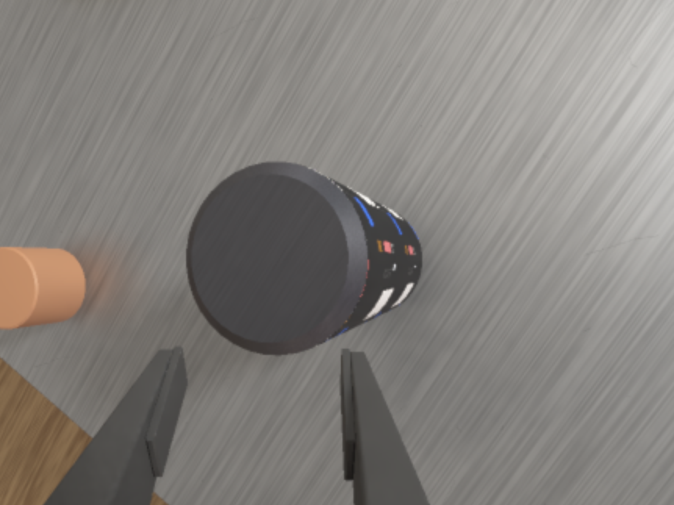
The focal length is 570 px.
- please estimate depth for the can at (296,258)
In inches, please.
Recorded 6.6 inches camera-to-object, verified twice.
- 6.6 inches
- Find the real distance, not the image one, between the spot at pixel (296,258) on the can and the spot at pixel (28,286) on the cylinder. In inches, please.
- Roughly 9 inches
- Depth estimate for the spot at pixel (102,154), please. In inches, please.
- Roughly 14.2 inches
